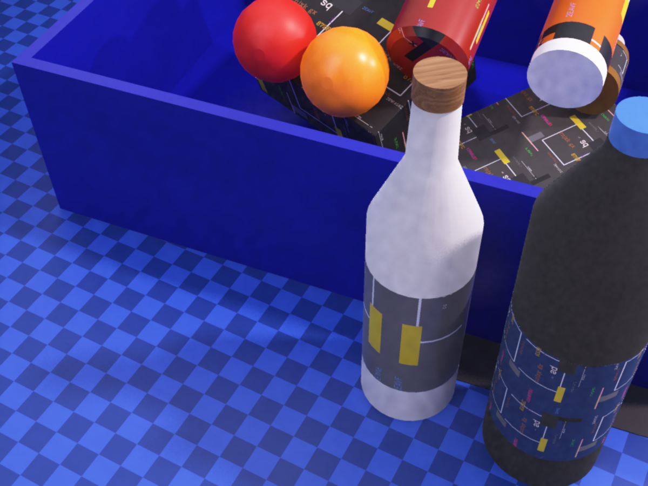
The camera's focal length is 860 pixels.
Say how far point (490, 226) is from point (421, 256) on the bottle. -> 11.7 cm
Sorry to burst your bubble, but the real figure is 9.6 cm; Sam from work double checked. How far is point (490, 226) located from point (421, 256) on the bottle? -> 9.6 cm
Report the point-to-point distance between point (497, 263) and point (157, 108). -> 24 cm
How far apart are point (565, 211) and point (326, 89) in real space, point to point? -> 25.6 cm
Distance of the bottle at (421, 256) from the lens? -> 43.7 cm
